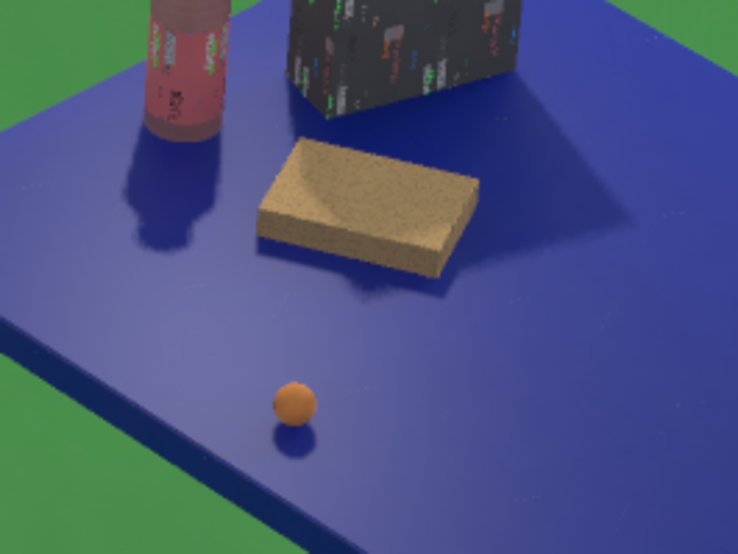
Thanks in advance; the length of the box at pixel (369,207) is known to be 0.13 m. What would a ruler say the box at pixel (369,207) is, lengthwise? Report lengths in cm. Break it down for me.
Physical size ≈ 13.0 cm (from the question)
No estimate is needed, so the answer is 13.0 cm.
